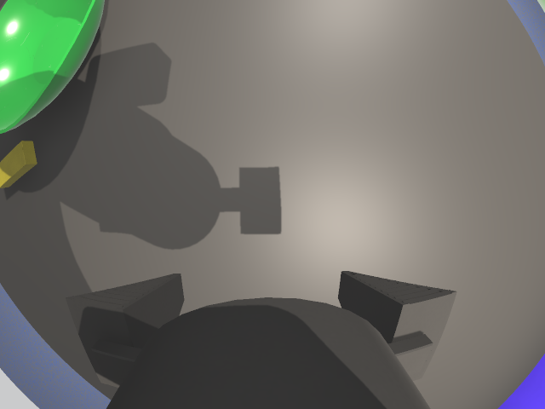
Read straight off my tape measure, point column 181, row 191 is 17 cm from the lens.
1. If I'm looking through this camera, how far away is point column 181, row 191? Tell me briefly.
Depth: 17 cm.
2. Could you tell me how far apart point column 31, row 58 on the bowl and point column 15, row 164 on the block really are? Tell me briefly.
It comes to 12.2 cm.
